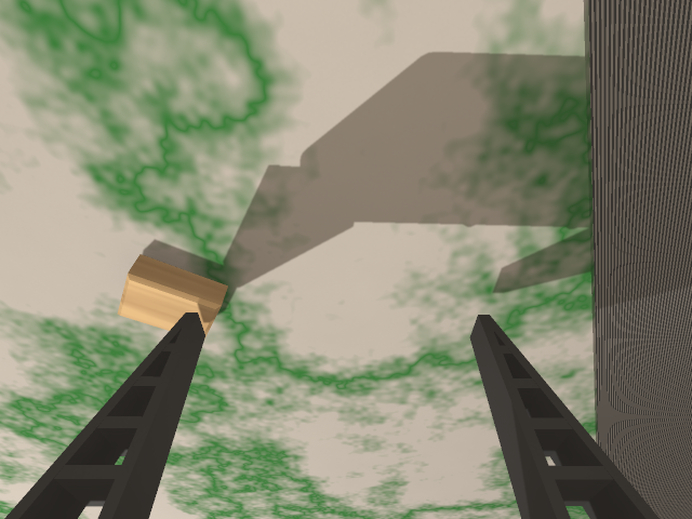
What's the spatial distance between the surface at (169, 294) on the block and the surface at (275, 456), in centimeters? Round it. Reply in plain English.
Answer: Estimated: 17cm.
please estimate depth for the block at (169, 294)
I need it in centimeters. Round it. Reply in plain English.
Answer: I'd estimate 14cm.
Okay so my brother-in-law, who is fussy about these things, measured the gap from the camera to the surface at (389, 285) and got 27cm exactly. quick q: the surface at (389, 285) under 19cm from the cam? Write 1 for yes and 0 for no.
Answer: 0
